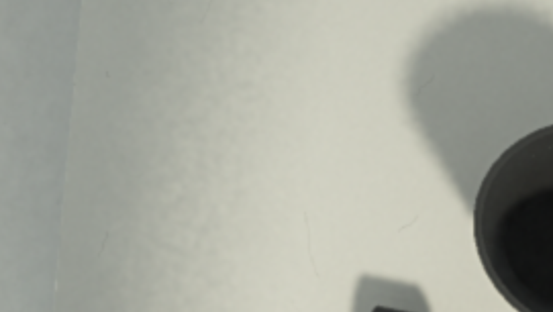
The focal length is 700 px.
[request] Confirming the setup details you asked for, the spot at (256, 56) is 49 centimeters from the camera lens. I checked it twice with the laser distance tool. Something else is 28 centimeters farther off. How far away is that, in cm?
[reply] 77
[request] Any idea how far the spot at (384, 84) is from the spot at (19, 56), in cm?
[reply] 161.3
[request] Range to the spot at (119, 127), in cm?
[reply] 50.7
